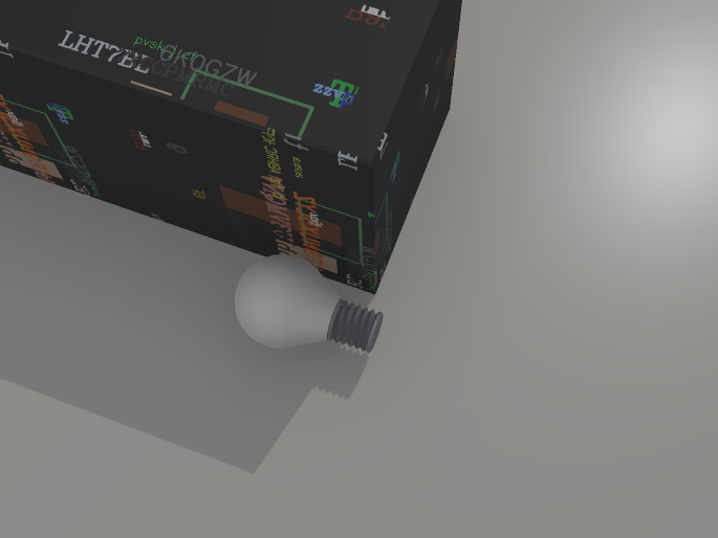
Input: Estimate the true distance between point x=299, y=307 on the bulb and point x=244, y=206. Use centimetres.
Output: 3
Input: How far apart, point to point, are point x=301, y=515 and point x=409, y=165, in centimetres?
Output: 9.6
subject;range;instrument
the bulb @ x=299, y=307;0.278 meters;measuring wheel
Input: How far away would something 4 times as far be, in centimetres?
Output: 111.2
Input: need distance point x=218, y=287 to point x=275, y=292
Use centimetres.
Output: 3.4
